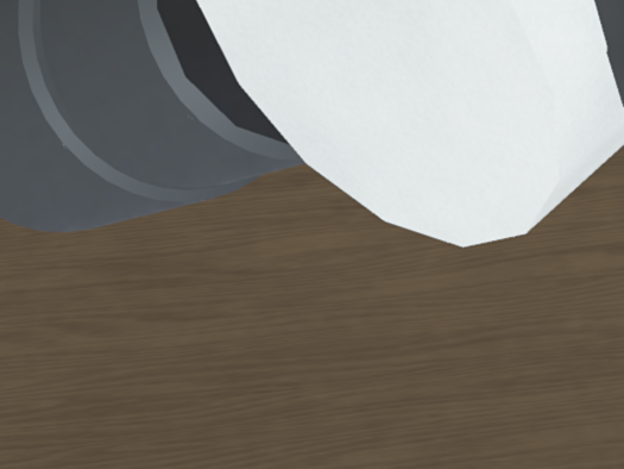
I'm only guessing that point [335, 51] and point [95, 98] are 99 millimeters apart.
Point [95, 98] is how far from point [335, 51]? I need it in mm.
92
